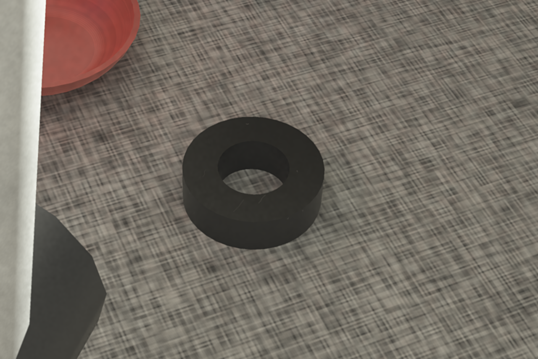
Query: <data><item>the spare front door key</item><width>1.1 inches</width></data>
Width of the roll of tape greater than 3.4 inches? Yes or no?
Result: no
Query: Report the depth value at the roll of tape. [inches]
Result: 19.4 inches
